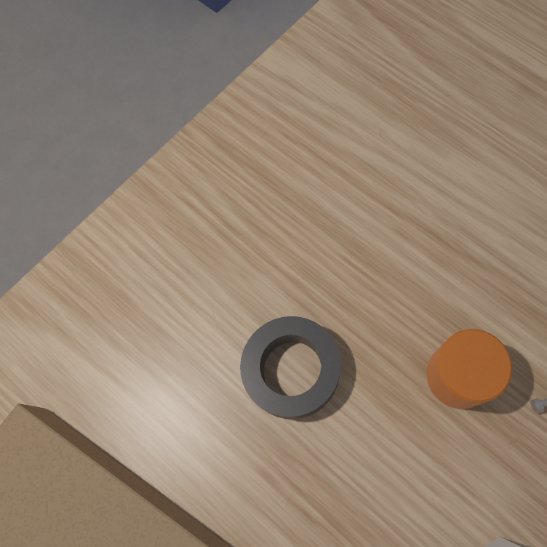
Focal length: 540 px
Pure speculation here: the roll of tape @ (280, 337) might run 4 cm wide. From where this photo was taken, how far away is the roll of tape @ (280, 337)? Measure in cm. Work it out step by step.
Physical span ≈ 5.2 cm
Opposite edges: (255, 402), (327, 331)
Apparent span = √((327 - 255)² + (402 - 331)²) = 101 px
Depth = focal length · physical span / apparent span = 540 · 5.2 / 101 = 27.8 cm
